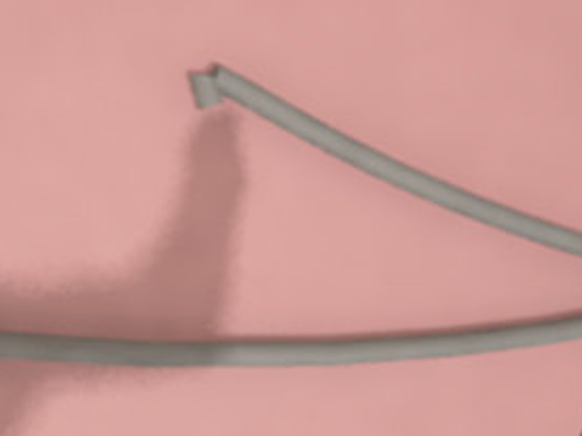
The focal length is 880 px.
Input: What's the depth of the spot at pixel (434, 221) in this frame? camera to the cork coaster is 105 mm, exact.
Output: Approximately 251 mm
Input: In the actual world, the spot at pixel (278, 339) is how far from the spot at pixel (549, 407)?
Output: Approximately 87 mm
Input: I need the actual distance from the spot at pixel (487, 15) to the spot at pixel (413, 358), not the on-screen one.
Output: Approximately 98 mm
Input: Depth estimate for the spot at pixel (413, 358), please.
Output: Approximately 242 mm
